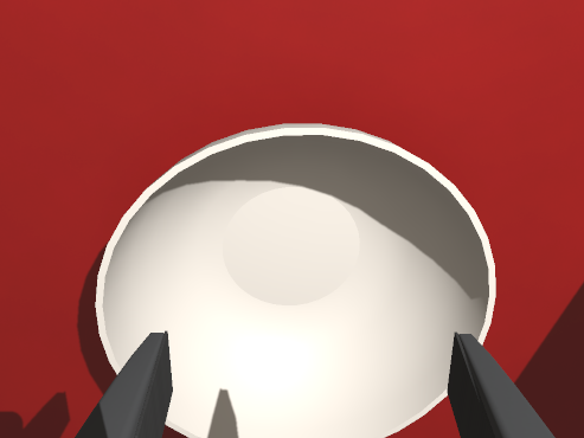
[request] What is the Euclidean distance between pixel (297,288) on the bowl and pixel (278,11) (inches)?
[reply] 5.7 inches.
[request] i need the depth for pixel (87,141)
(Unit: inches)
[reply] 12.6 inches.
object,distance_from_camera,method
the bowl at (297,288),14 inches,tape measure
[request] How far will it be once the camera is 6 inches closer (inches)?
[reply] 8 inches.
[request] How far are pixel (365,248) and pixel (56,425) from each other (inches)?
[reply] 8.2 inches.
